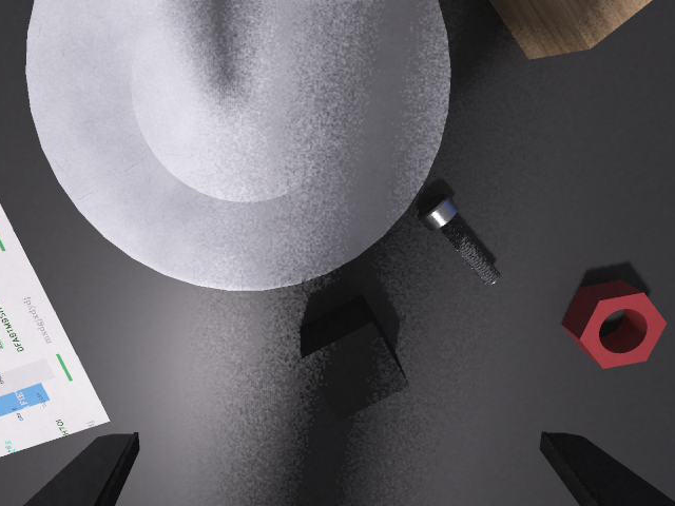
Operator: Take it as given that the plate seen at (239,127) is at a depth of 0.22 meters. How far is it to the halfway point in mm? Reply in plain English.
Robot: It works out to 110 millimetres.
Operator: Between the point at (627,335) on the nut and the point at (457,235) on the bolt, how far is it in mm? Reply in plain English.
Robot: 93 millimetres
